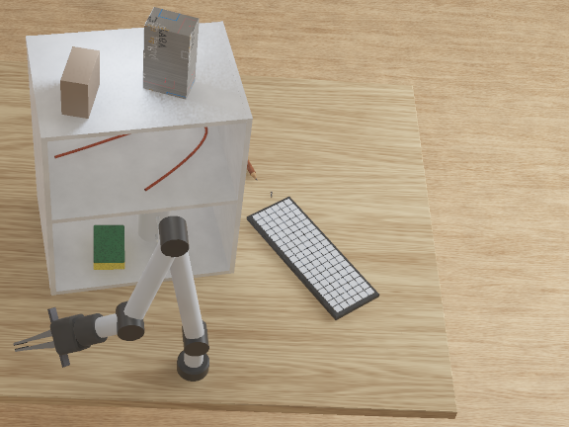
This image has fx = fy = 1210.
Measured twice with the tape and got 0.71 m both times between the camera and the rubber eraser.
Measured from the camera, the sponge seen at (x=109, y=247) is 2.79 m away.
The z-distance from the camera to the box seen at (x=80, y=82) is 2.34 m.
